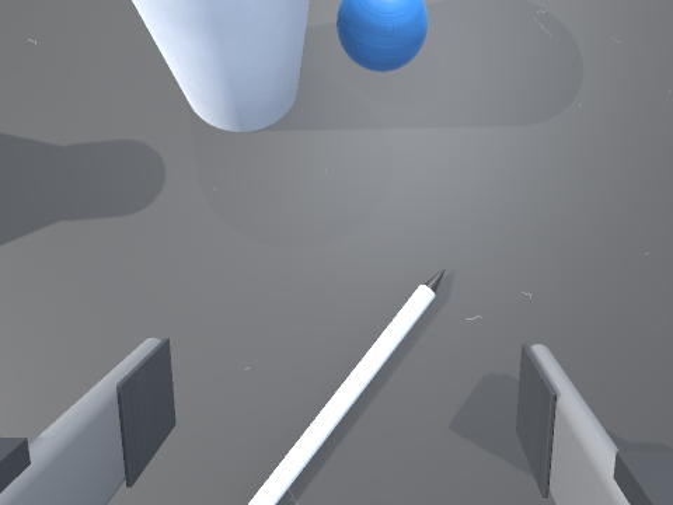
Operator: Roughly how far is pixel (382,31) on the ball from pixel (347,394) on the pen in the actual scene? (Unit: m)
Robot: roughly 0.144m
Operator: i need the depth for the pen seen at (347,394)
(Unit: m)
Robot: roughly 0.205m
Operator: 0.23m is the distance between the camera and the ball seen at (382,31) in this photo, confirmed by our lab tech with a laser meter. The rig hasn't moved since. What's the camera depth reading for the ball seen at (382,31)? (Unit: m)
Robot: 0.23m
